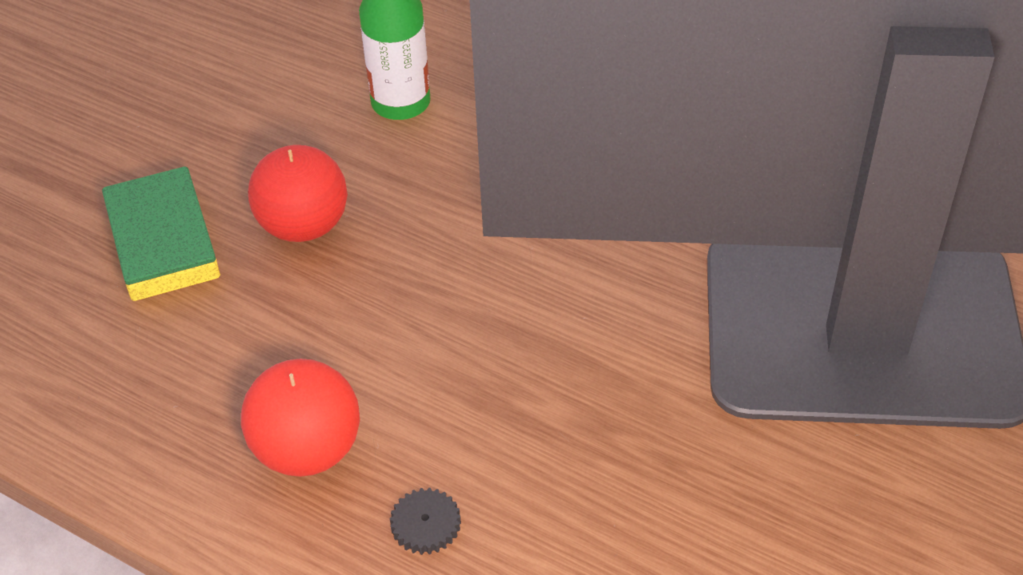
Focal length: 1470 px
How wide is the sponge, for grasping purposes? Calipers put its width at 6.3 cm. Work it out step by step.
Physical size ≈ 6.3 cm, as given
So the width is 6.3 cm.
